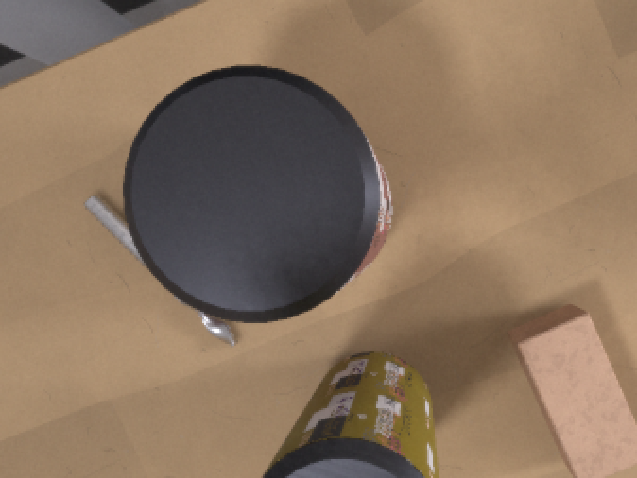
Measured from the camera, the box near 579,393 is 258 mm away.
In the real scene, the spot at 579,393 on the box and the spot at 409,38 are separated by 168 mm, point to point.
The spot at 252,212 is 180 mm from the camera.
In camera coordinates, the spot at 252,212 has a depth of 180 mm.
